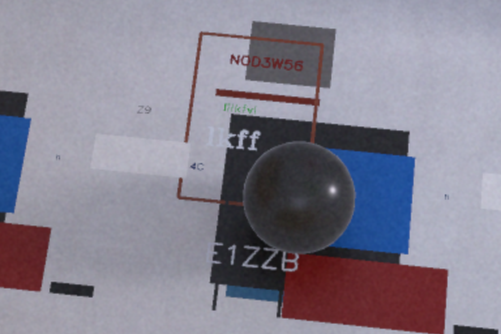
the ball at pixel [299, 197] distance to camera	1.24 m
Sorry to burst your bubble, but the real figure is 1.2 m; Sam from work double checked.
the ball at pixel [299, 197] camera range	1.2 m
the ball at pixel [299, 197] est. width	0.06 m
